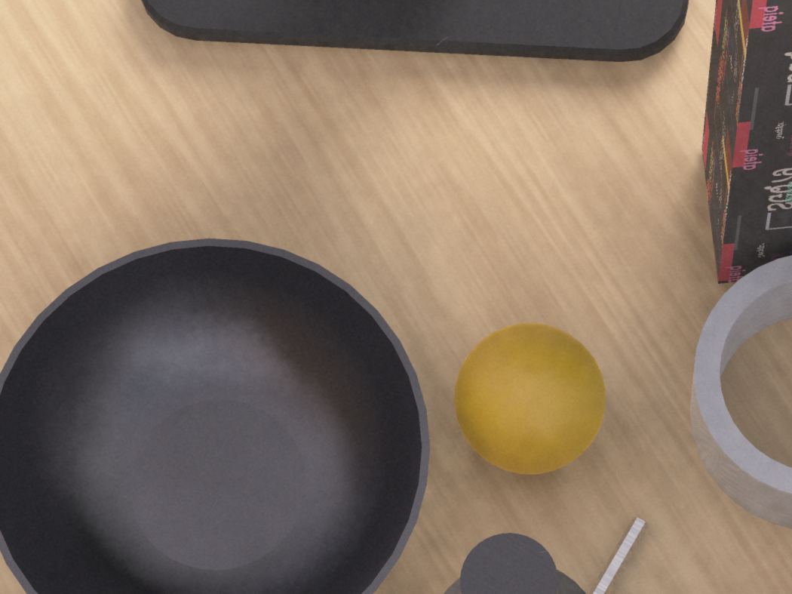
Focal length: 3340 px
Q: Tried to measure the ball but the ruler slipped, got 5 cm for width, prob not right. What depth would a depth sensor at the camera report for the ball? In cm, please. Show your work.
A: Physical span: about 5.5 cm
Opposite edges: (455, 395), (604, 401)
Apparent span = sqrt((604 - 455)^2 + (401 - 395)^2) = 149 px
Distance from the camera = focal length * physical span / apparent span = 3340 * 5.5 / 149 = 123.3 cm
